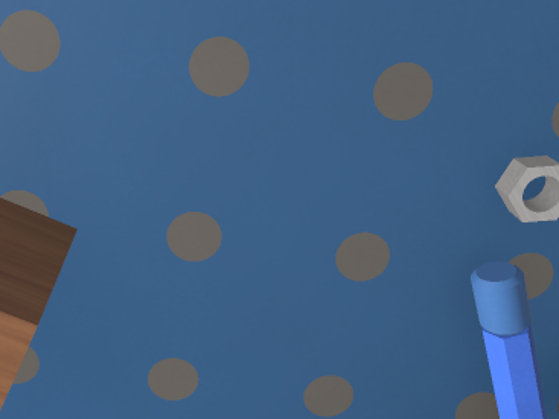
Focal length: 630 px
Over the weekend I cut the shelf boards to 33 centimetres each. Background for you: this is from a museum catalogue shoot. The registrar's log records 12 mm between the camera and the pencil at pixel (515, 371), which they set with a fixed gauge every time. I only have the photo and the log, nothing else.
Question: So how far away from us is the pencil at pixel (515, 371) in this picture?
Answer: 12 mm can't be right. It looks like about 12 centimetres.

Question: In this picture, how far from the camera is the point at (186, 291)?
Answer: Around 11 centimetres.

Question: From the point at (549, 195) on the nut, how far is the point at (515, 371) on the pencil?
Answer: Around 3 centimetres.

